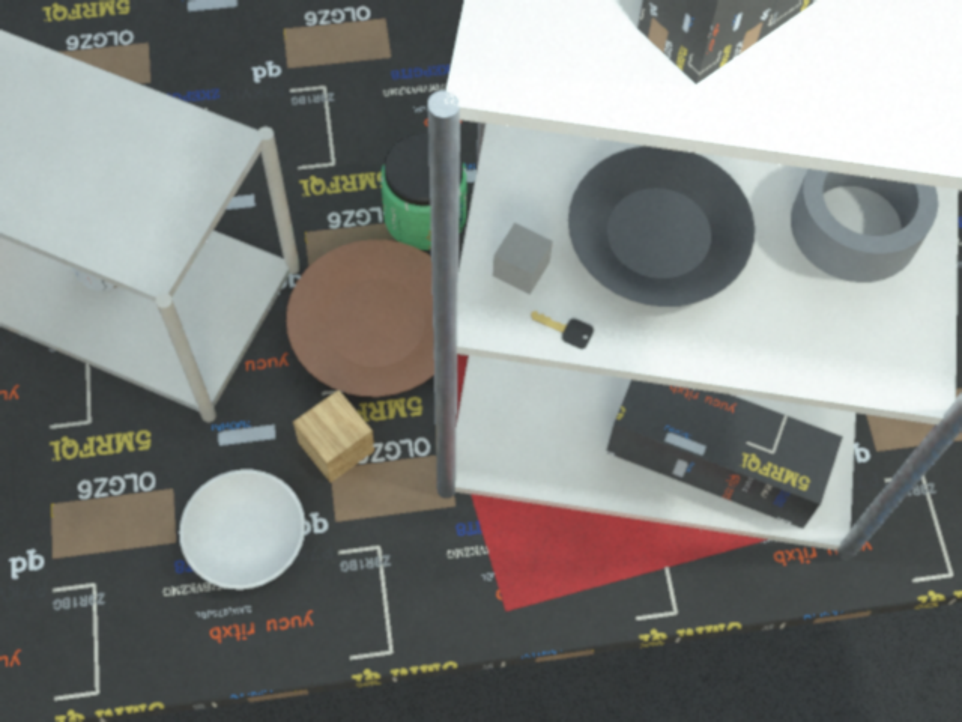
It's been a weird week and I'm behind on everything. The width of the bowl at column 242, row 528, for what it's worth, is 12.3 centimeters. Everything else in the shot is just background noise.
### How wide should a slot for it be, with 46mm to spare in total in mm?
169mm

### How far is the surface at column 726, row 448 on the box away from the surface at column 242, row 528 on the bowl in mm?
~501mm

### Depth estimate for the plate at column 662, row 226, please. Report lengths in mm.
~1221mm

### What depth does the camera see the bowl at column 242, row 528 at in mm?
~1465mm

